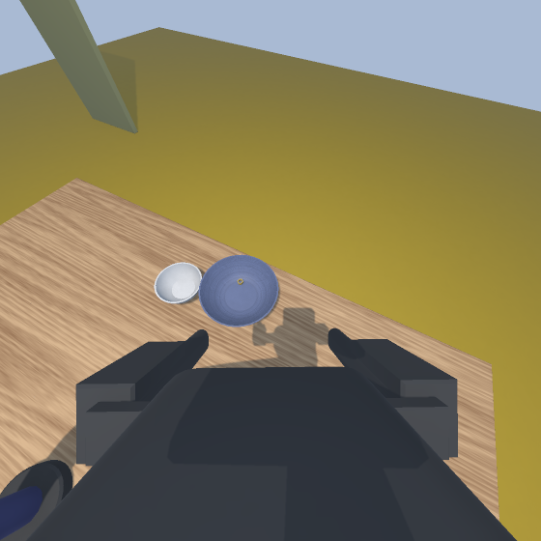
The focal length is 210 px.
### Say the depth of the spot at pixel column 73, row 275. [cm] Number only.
48.9

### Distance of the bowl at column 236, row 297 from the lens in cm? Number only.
47.3

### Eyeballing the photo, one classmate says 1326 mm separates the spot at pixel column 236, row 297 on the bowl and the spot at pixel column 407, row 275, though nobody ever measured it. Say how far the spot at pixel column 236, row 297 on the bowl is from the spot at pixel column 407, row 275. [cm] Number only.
135.8

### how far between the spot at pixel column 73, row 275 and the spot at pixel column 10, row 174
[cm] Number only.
229.9

